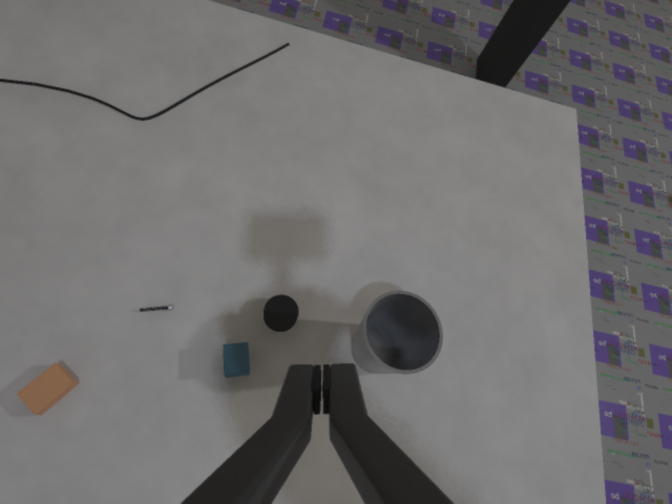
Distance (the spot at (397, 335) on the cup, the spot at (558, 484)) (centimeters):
21.8
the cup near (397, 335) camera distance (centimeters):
43
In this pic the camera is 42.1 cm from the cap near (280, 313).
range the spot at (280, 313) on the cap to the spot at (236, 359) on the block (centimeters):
6.3
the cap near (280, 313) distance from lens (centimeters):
42.1
